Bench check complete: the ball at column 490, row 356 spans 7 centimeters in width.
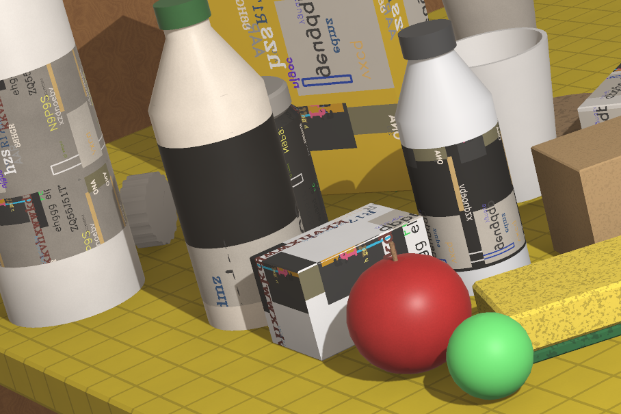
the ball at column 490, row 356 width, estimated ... 7 centimeters
